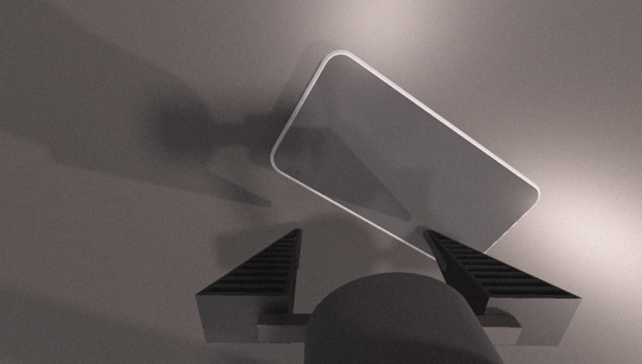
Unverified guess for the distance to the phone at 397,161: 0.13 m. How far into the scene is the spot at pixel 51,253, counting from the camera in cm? 18.4
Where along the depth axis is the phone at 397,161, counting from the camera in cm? 15.1
